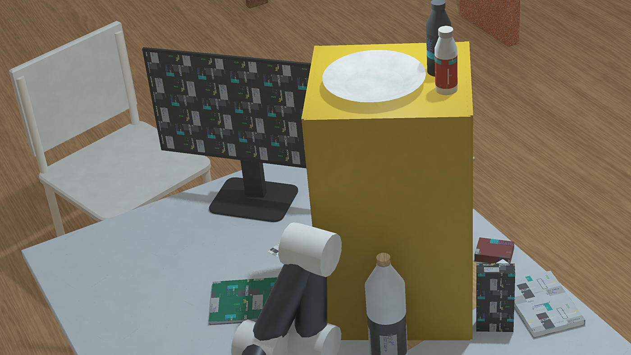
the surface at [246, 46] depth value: 532 centimeters
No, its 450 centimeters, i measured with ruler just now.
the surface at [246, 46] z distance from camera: 450 centimeters
